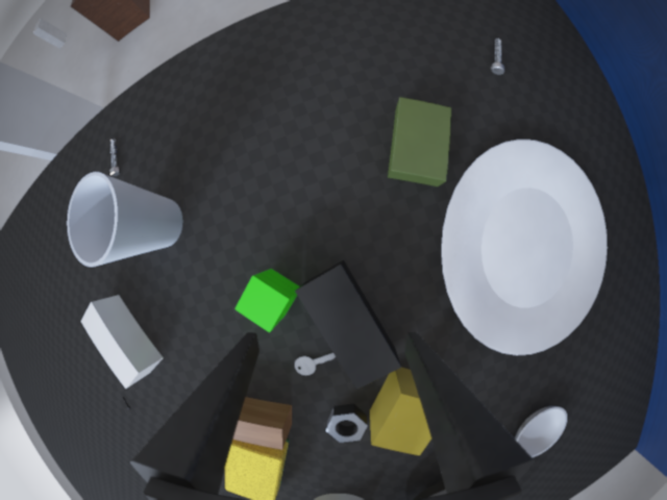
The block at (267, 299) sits 225mm from the camera.
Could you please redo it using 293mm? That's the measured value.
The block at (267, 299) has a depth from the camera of 293mm.
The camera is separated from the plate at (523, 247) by 325mm.
